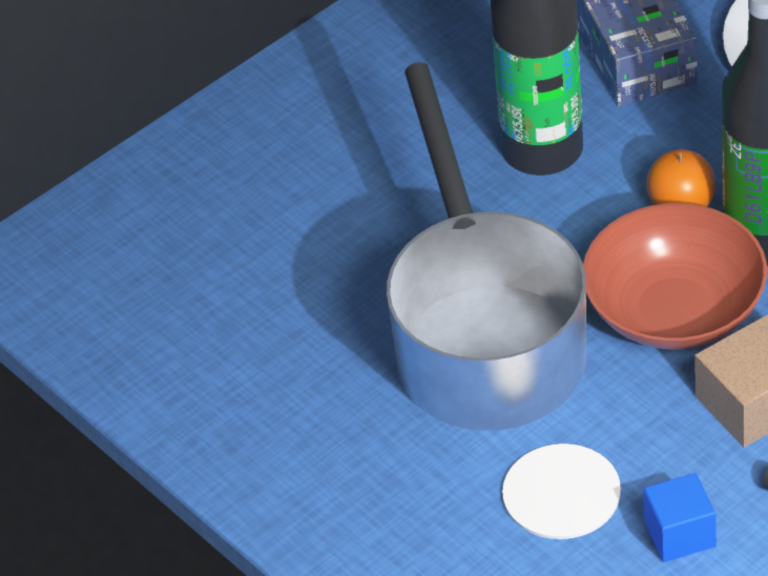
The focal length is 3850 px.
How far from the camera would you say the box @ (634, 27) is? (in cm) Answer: 354
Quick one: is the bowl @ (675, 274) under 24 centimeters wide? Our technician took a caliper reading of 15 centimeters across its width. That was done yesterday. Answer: yep
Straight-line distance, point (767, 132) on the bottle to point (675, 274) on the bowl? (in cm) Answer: 18
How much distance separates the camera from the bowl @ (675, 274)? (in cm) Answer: 325
